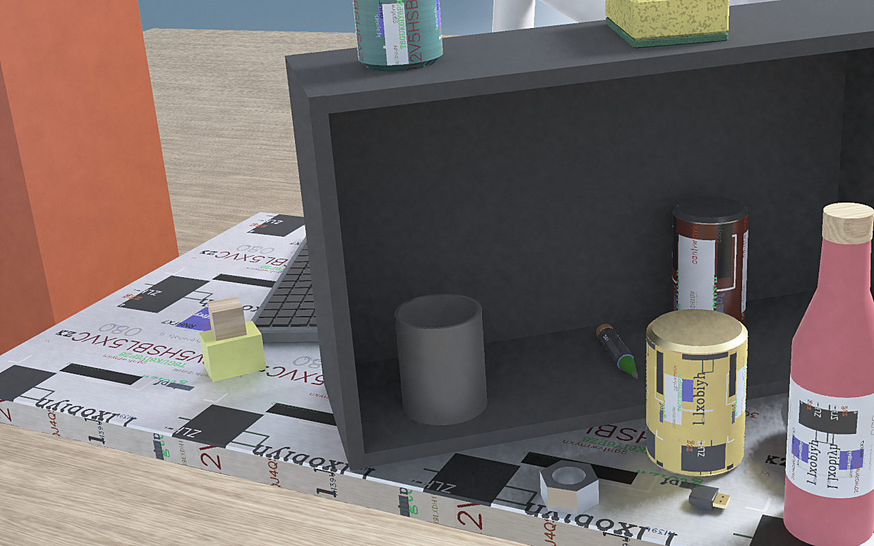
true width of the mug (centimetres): 7
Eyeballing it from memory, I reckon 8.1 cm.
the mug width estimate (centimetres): 7
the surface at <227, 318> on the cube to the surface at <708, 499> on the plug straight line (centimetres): 47.4
